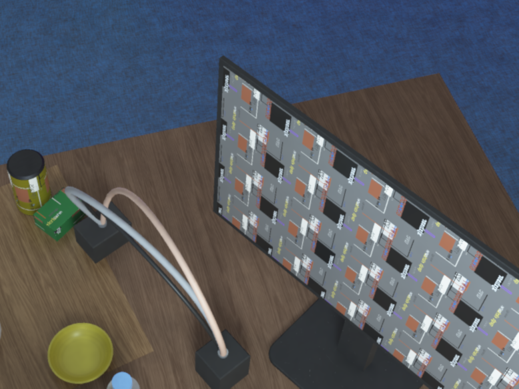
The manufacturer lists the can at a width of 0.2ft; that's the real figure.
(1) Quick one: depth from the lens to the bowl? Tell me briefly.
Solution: 4.8ft.
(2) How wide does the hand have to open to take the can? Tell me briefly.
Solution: No need to estimate: it's 0.2ft.
